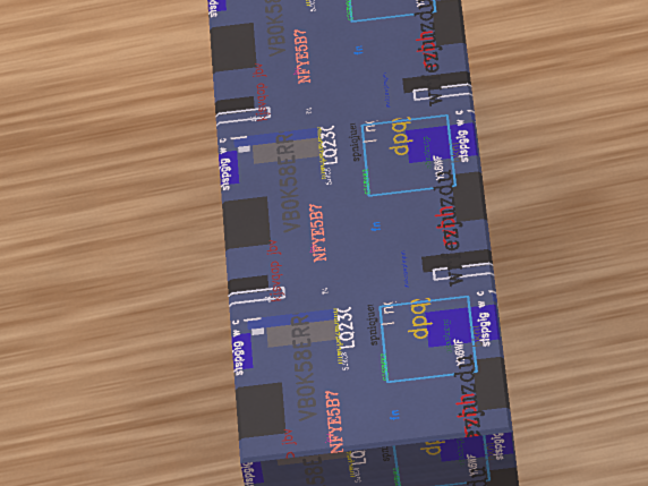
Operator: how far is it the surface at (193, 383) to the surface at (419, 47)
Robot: Approx. 0.227 meters.
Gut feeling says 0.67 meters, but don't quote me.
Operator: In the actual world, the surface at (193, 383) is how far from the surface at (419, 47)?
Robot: Approx. 0.227 meters.
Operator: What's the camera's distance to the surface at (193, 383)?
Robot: Approx. 1.247 meters.
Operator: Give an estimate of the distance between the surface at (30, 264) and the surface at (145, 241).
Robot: Approx. 0.032 meters.
